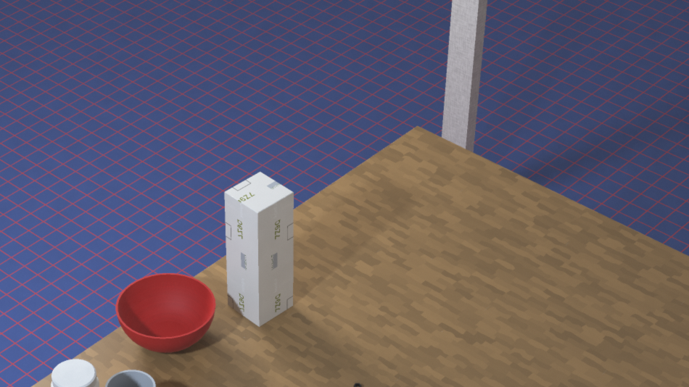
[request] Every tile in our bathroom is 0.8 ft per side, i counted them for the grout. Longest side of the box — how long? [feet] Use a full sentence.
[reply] The longest visible dimension of the box is 0.8 ft.
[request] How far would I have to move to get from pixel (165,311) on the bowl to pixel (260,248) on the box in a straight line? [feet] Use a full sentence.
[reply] The distance from pixel (165,311) on the bowl to pixel (260,248) on the box is 0.7 ft.
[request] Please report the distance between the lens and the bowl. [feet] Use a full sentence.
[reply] The camera is separated from the bowl by 7.8 ft.
